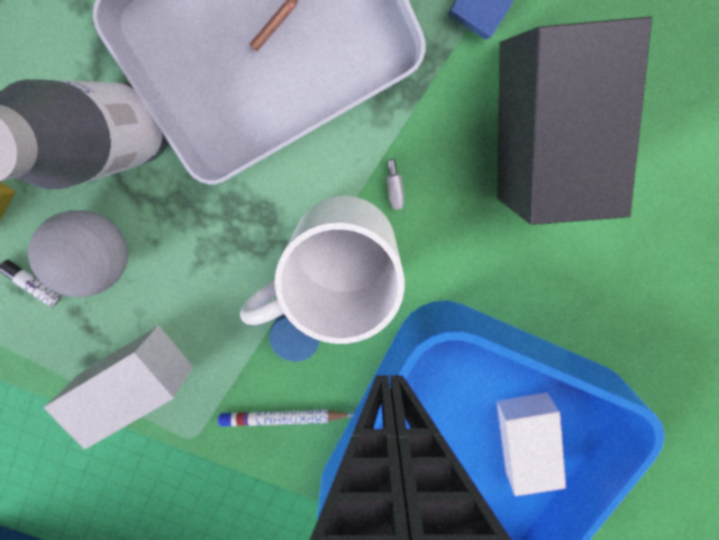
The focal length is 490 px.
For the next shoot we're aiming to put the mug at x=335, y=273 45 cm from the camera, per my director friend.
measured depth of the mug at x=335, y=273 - 35 cm
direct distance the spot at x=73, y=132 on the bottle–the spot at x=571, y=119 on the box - 24 cm
